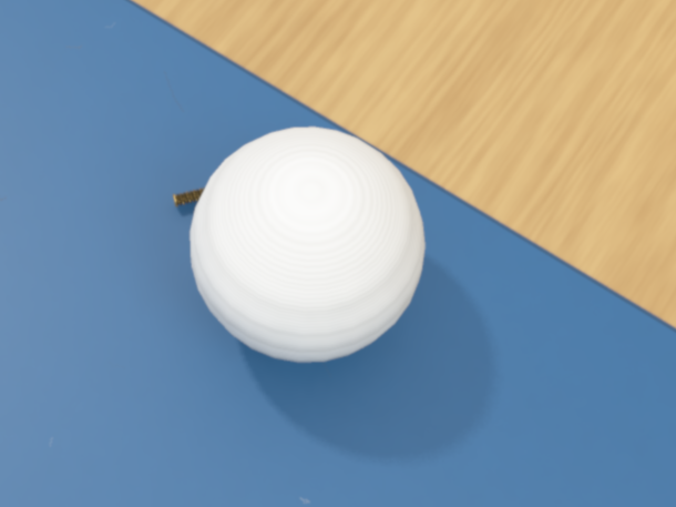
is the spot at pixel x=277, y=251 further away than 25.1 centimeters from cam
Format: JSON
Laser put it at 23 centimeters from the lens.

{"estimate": false}

